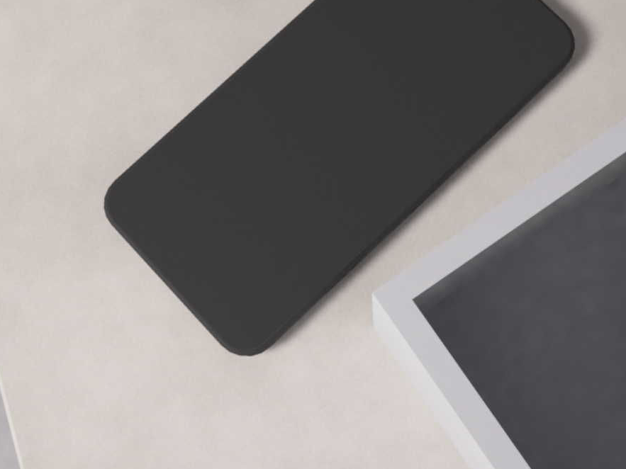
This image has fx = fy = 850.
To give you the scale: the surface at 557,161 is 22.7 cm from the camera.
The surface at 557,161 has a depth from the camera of 22.7 cm.
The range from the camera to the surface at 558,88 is 23 cm.
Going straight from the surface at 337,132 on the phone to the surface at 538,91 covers 5.5 cm.
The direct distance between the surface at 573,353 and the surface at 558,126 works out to 6.1 cm.
